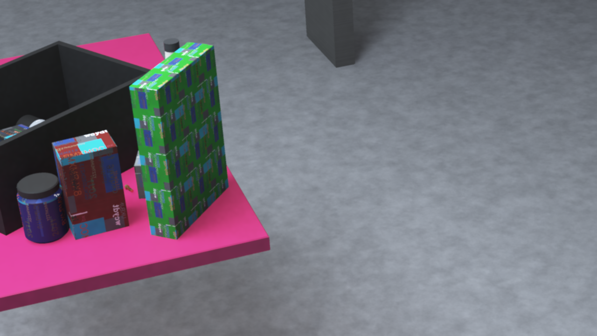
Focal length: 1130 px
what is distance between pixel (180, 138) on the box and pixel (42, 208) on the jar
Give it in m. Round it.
0.3
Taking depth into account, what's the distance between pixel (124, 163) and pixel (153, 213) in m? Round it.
0.3
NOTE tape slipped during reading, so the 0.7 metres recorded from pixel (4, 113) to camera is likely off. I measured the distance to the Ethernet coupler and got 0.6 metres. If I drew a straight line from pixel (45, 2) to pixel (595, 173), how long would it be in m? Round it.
3.1
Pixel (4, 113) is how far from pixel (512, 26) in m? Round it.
3.2
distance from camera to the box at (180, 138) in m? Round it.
1.9
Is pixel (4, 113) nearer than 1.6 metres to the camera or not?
No.
